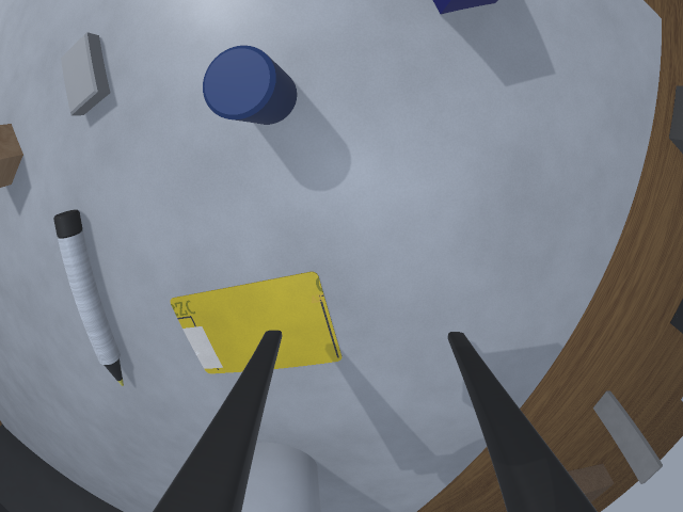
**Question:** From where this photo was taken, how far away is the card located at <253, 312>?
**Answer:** around 14.9 centimeters

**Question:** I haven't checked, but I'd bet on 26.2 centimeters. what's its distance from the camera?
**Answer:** around 14.9 centimeters

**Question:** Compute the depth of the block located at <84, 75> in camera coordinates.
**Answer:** around 9.5 centimeters

